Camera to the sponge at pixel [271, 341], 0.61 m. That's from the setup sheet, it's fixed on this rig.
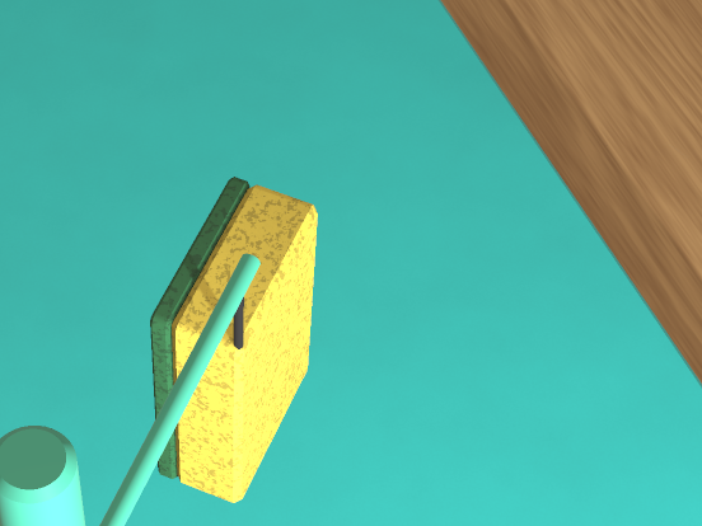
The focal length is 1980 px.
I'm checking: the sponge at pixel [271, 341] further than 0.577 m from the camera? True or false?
True
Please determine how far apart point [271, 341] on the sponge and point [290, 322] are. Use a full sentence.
A string stretched from point [271, 341] on the sponge to point [290, 322] would measure 0.019 m.
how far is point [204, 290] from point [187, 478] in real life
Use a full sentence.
Taking depth into account, point [187, 478] and point [204, 290] are 0.088 m apart.
